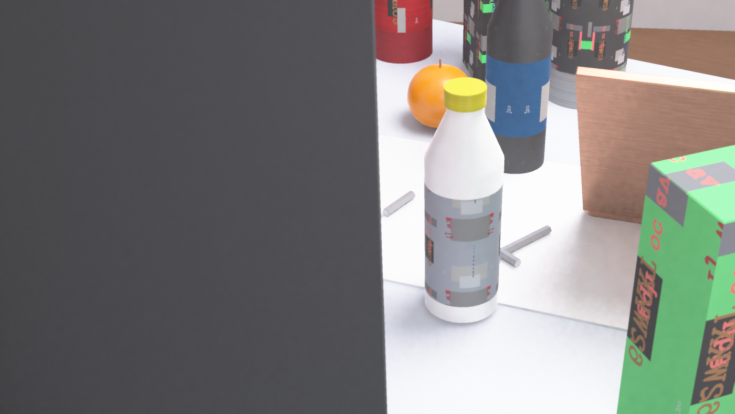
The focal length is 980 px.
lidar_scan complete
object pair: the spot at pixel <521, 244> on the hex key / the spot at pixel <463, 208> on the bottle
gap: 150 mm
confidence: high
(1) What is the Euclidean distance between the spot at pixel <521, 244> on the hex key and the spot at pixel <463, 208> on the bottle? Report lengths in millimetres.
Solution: Based on your figure, 150 mm.
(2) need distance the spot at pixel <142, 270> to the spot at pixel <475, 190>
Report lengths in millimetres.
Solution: Straight line: 301 mm.
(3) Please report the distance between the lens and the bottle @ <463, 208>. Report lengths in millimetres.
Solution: Depth: 697 mm.
